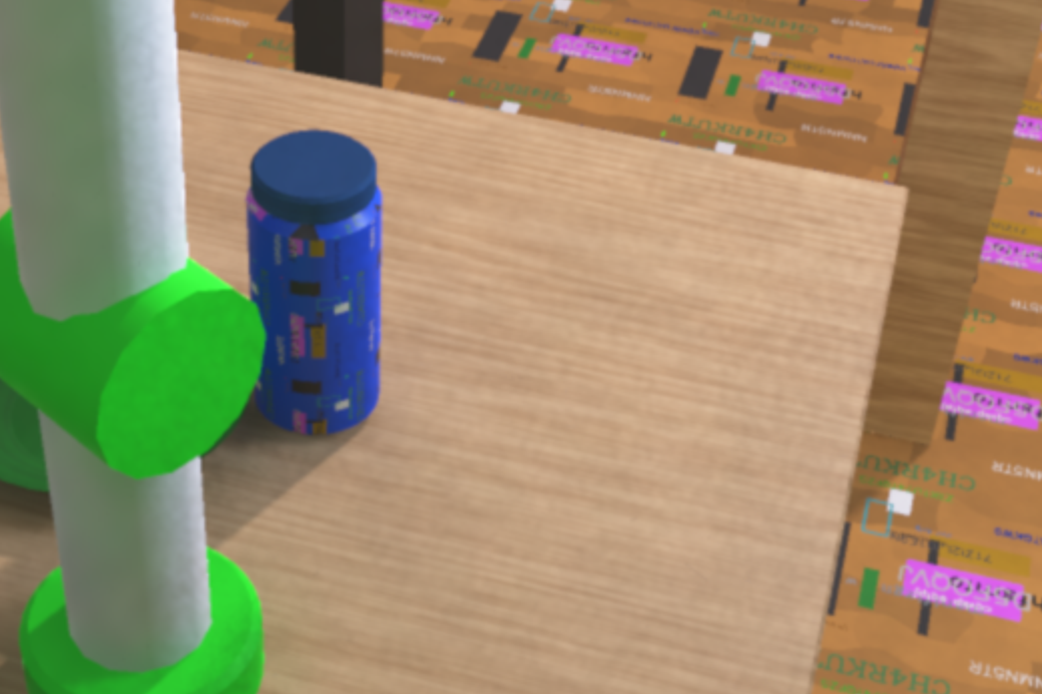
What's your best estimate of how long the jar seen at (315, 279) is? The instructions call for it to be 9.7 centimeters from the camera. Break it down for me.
Distance ≈ 89.1 cm
Edge pixels: (314, 131), (314, 434)
Size in pixels = 434 - 131 = 303 px
Focal length ≈ 1910 px
Actual size = distance × size in pixels / focal length = 89.1 × 303 / 1910 = 14.1 cm
